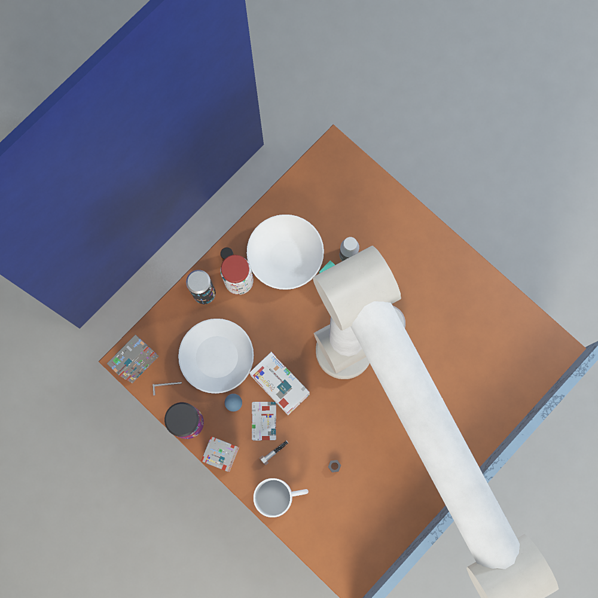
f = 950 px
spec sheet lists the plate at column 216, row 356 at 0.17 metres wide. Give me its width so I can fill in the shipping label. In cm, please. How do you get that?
True span ≈ 17.0 cm, as given
Answer: 17.0 cm
